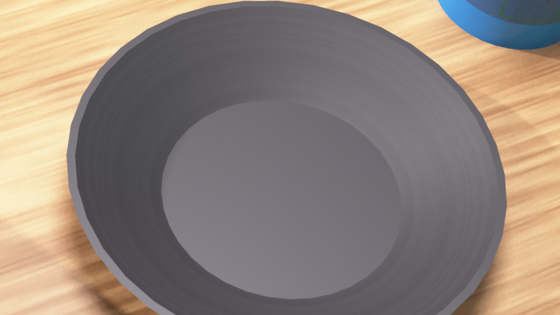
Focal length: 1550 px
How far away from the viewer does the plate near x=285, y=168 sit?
Close to 56.9 cm.
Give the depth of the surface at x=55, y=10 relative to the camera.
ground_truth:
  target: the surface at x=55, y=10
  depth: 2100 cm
2100 cm can't be right. It looks like about 60.4 cm.
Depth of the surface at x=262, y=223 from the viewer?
That's 55.3 cm.
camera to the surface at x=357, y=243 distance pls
About 55.3 cm.
